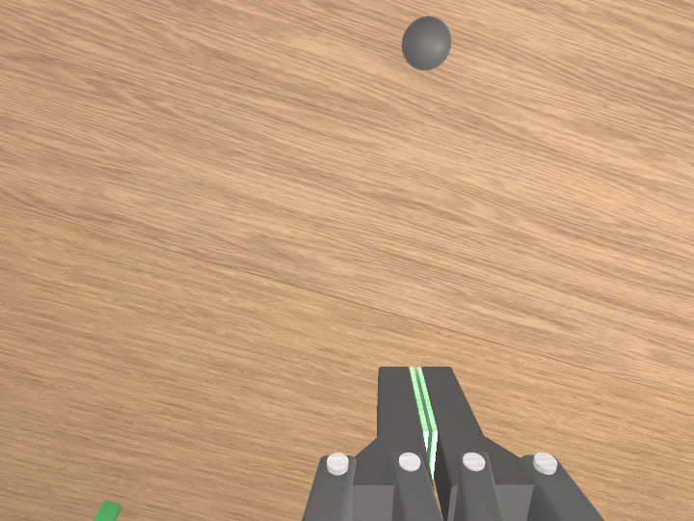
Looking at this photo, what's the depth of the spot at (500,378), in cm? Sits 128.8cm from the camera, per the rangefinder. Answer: 128.8
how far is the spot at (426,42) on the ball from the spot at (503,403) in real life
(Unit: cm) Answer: 119
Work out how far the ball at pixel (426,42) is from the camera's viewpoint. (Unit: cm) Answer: 35.4
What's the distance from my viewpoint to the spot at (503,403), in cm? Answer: 132
